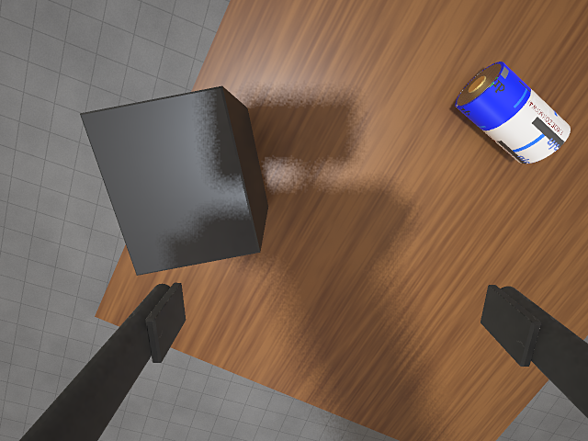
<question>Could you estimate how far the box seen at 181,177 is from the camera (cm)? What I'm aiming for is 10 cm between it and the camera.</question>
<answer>12.5cm.</answer>
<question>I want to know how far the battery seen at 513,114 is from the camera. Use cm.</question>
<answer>18.4cm.</answer>
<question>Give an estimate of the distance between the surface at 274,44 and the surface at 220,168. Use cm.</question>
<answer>11.9cm.</answer>
